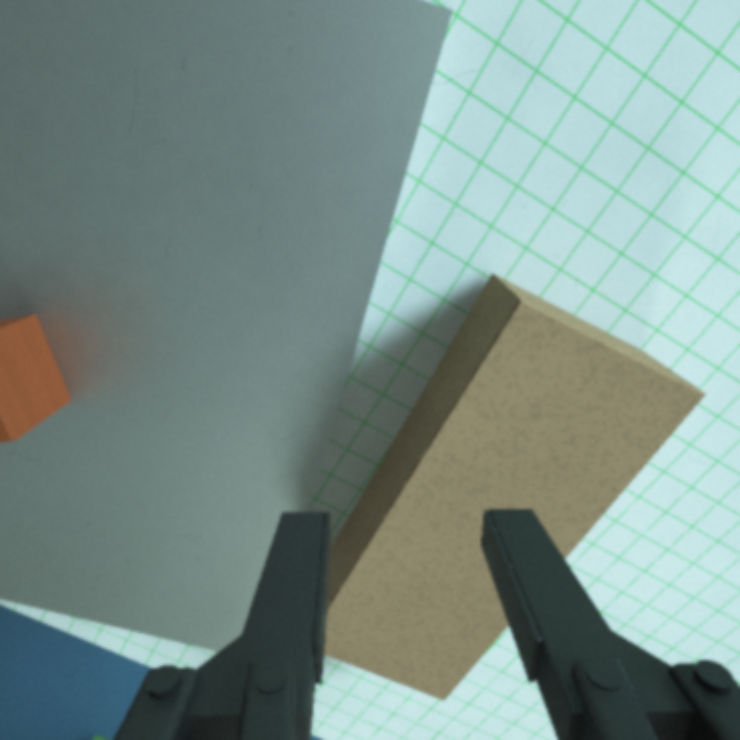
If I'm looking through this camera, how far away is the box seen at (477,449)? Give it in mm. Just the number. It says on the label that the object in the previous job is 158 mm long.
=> 181
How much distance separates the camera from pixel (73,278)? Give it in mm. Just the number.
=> 207
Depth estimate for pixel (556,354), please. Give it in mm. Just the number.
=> 168
